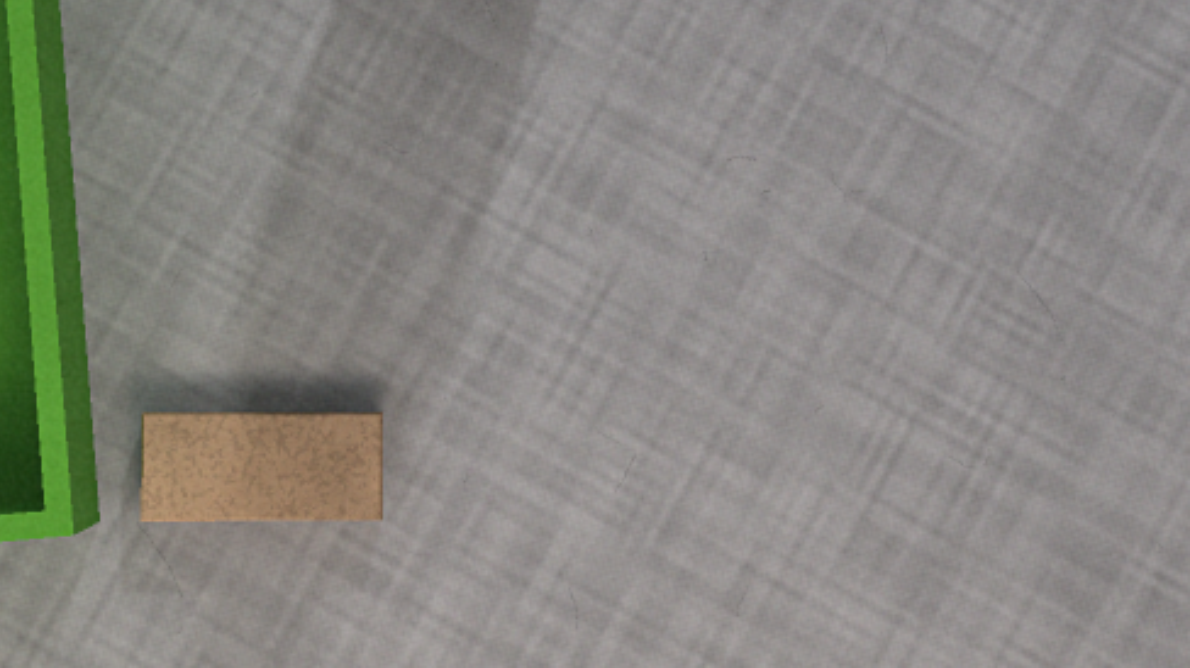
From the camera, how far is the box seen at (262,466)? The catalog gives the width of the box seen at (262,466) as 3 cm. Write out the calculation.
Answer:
Physical size ≈ 3.0 cm (your figure)
Opposite edges: (262, 413), (262, 520)
Apparent size = 520 − 413 = 107 px
Focal length ≈ 2990 px
Distance = focal length × physical size / apparent size = 2990 × 3.0 / 107 = 83.8 cm
